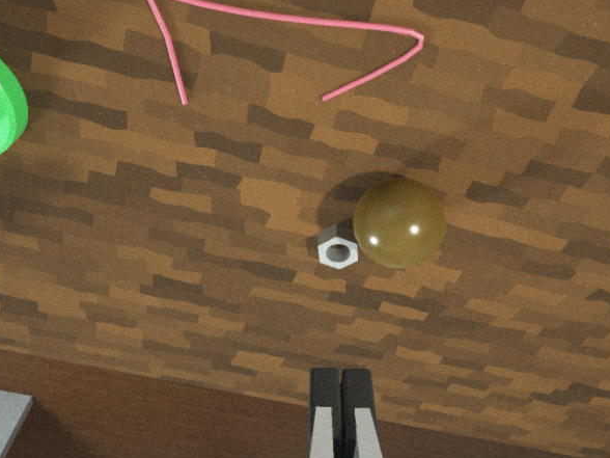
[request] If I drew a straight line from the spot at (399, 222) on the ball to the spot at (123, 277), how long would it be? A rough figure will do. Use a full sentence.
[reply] A string stretched from the spot at (399, 222) on the ball to the spot at (123, 277) would measure 11 inches.
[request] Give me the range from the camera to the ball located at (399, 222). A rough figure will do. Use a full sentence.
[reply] The camera is separated from the ball located at (399, 222) by 13 inches.
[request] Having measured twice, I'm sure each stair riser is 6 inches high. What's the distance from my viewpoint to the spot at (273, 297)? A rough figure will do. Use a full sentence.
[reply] Measured from the camera, the spot at (273, 297) is 18 inches away.
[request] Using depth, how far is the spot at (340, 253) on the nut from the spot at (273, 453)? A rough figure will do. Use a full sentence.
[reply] The 3D distance between the spot at (340, 253) on the nut and the spot at (273, 453) comes to 96 inches.
